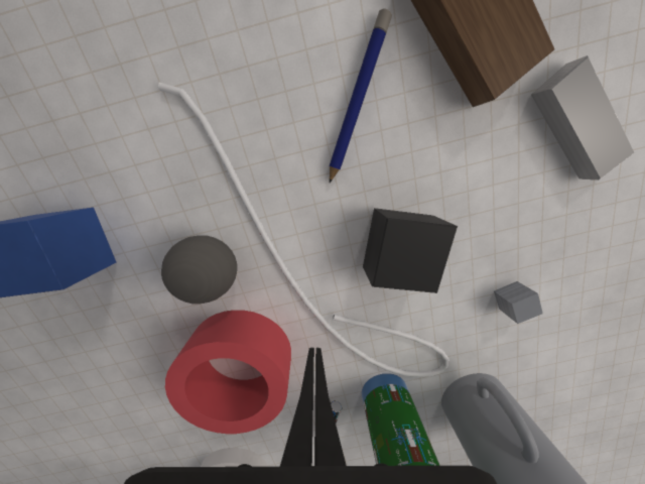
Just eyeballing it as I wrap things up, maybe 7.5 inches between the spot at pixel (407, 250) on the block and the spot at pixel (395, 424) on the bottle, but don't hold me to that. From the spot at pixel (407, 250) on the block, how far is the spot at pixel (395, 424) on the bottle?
I'd say 6.7 inches.
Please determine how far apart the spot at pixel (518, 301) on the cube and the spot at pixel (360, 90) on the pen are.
Looks like 9.4 inches.
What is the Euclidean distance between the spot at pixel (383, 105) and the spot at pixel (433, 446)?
~16.5 inches
